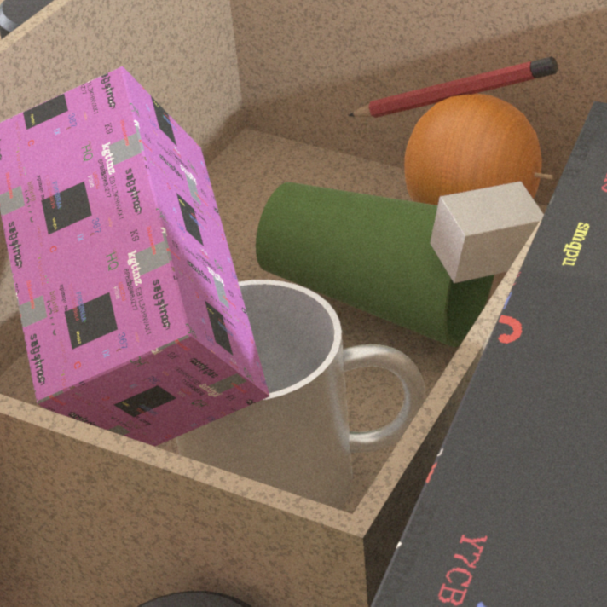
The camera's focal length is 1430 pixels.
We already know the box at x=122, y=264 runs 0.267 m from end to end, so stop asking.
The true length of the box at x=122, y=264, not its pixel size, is 0.267 m.
